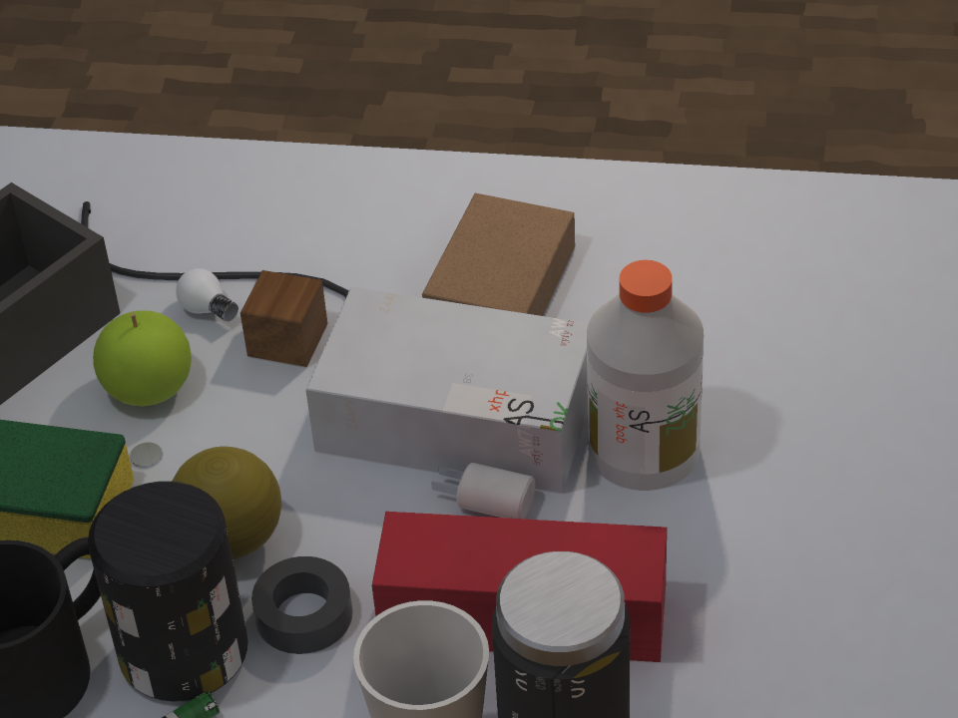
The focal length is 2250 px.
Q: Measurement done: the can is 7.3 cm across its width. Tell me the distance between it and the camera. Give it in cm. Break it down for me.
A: Physical size: about 7.3 cm (from the question)
Edges: (104, 608), (235, 573)
Size in pixels = sqrt((235 - 104)^2 + (608 - 573)^2) = 136 px
Depth = focal length * physical size / size in pixels = 2250 * 7.3 / 136 = 120.8 cm
